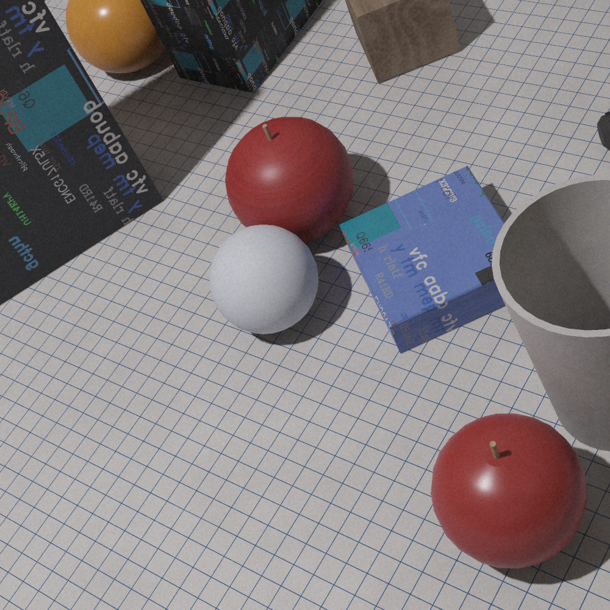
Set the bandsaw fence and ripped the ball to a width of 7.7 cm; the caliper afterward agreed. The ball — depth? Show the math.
True size = 7.7 cm, as given
Endpoints: (225, 240), (301, 317)
Apparent size = √((301 − 225)² + (317 − 240)²) = 108 px
Focal length ≈ 1070 px
Distance from the camera = focal length × true size ÷ apparent size = 1070 × 7.7 ÷ 108 = 76.3 cm
